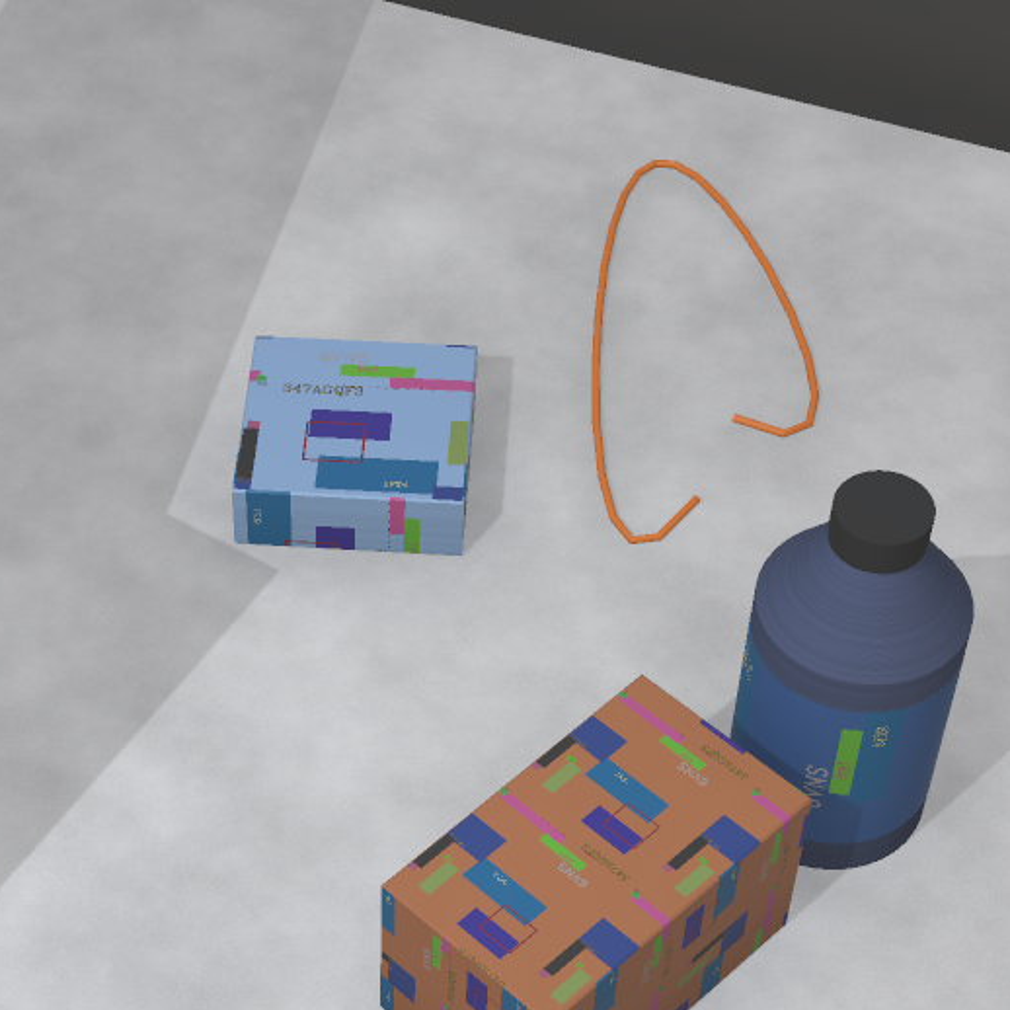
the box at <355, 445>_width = 3.3 in
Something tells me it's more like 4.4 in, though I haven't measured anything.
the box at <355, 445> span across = 3.3 in
